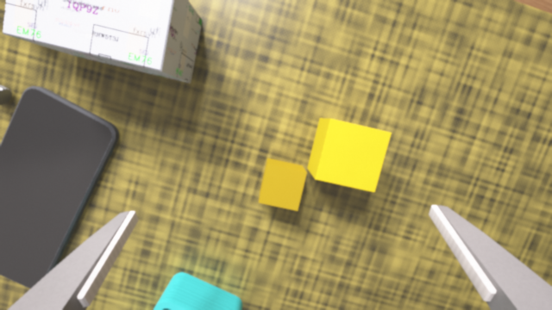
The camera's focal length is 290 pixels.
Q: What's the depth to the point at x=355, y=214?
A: roughly 23.4 cm
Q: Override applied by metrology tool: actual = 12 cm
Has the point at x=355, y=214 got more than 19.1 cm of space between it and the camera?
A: no
